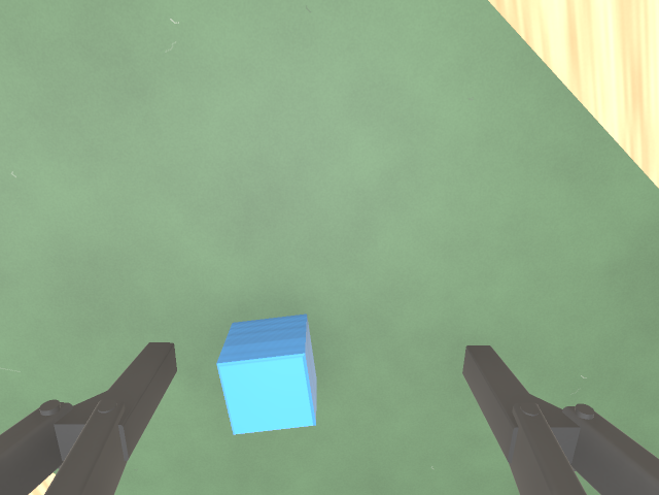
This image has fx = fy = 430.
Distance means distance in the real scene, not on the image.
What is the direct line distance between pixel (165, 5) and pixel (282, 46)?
About 3.7 cm, straight-line.
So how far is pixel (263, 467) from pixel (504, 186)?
It comes to 15.6 cm.
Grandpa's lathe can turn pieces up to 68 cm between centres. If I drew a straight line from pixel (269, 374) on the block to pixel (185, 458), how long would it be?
Roughly 8.2 cm.
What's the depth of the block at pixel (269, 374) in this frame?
The depth is 14.1 cm.
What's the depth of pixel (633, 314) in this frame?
Maybe 17.1 cm.
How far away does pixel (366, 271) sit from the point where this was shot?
The depth is 16.2 cm.
